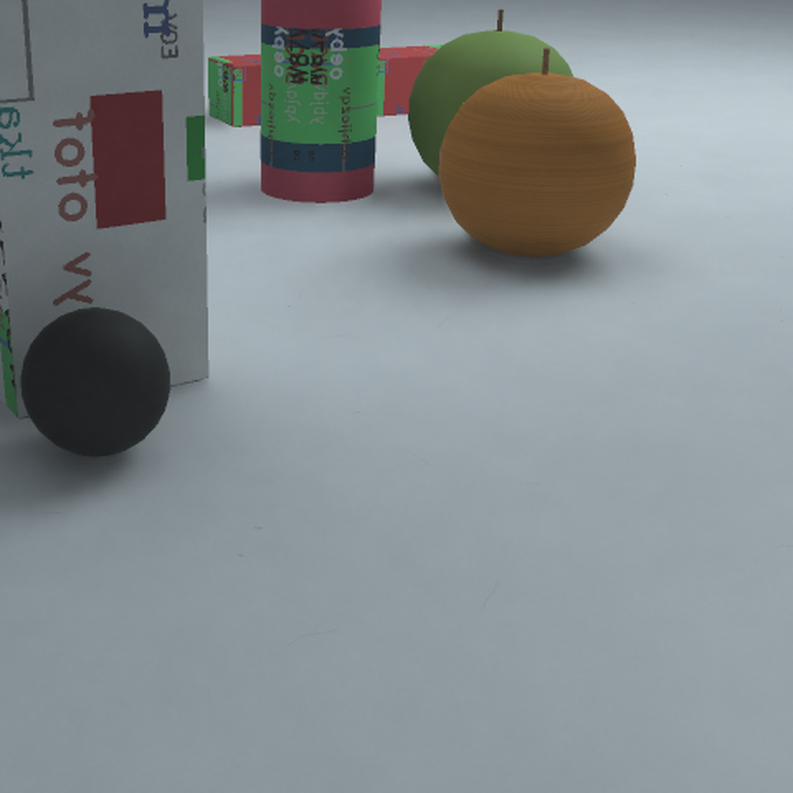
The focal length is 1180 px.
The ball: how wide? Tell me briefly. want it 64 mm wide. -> Roughly 38 mm.
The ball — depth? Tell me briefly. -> Roughly 296 mm.
